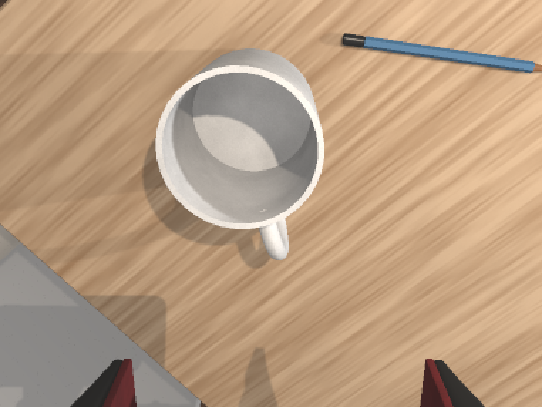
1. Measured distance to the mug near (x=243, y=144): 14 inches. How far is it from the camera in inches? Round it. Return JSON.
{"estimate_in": 14}
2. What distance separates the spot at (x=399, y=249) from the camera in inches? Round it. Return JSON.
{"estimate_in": 15}
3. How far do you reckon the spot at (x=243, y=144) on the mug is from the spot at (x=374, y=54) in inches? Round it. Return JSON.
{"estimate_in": 4}
